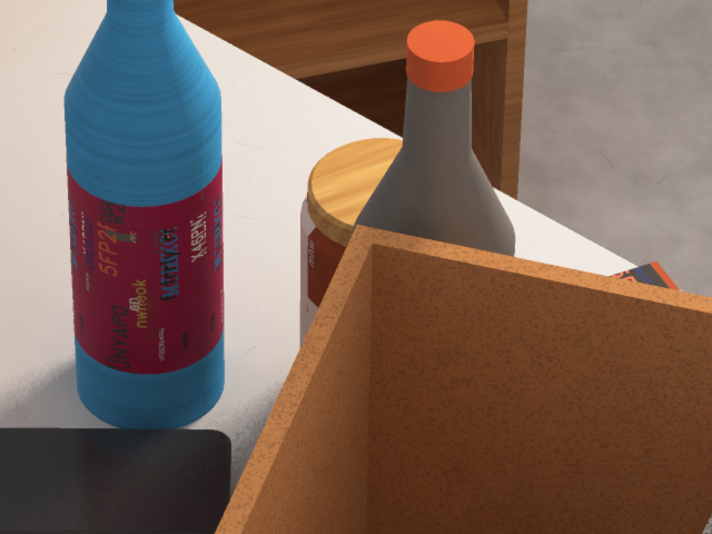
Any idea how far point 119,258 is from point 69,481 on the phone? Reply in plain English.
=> The 3D distance between point 69,481 on the phone and point 119,258 comes to 0.4 ft.
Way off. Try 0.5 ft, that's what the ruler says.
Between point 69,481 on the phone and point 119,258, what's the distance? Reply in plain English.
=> Point 69,481 on the phone and point 119,258 are 0.5 ft apart.
